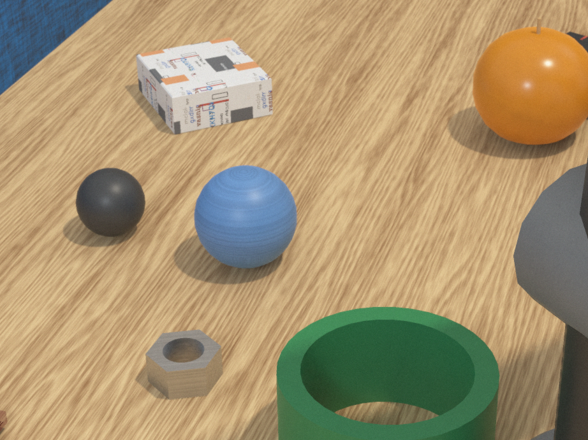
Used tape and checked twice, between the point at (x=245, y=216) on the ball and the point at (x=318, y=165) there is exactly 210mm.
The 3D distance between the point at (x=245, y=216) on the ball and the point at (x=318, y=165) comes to 210mm.
